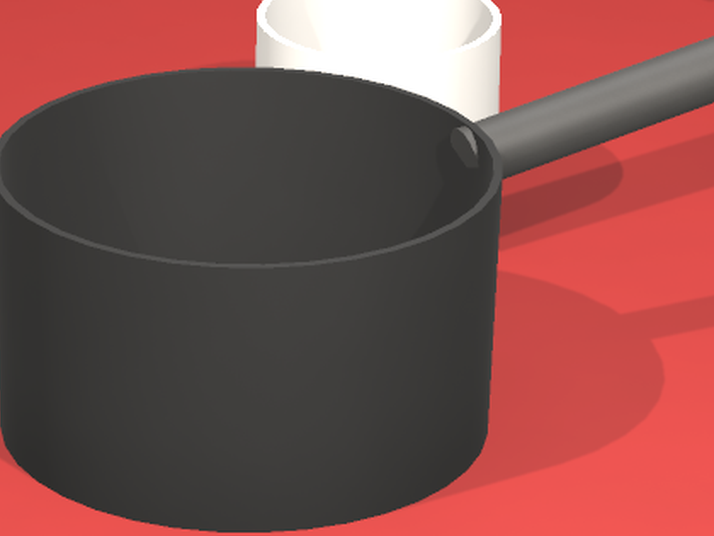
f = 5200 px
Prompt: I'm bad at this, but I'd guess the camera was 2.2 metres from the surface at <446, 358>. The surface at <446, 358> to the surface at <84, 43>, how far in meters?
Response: 0.42 metres

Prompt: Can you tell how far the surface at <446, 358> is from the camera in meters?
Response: 1.7 metres

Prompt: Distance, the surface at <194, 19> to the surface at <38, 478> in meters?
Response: 0.42 metres

